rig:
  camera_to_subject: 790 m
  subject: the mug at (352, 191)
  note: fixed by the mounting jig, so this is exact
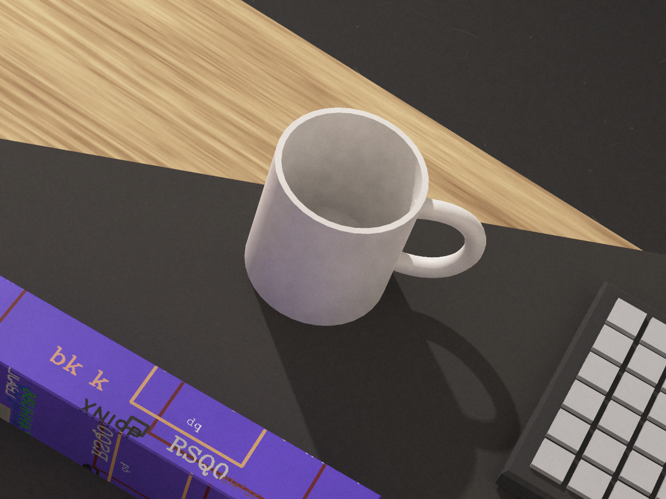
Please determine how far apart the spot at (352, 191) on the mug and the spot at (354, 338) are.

Estimated: 74 millimetres.

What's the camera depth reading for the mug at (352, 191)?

I think there's been a mix-up: it looks like 790 millimetres, not 790 m.

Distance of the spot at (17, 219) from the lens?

It's 764 millimetres away.

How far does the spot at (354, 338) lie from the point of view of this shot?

Depth: 768 millimetres.

